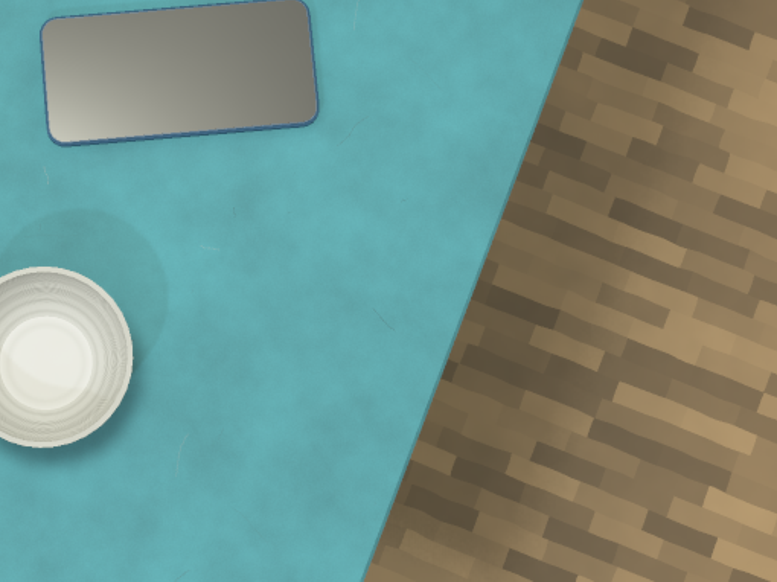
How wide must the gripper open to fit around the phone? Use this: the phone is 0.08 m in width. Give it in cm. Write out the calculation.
Real size = 8.0 cm (given)
So the width is 8.0 cm.
